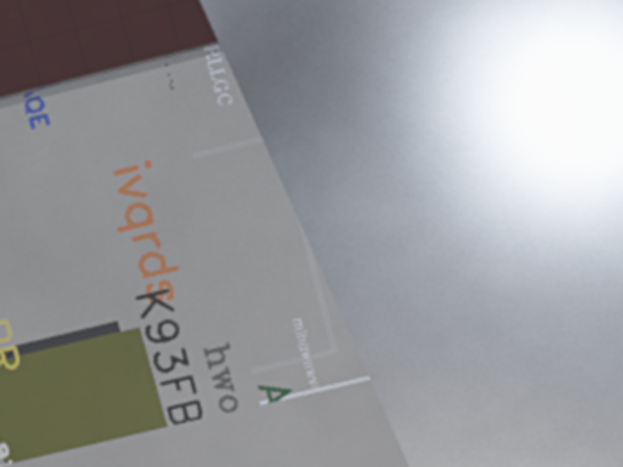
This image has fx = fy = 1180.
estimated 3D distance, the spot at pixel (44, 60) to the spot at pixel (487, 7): 84.3 centimeters.
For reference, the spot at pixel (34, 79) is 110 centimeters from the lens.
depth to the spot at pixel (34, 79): 110 centimeters.
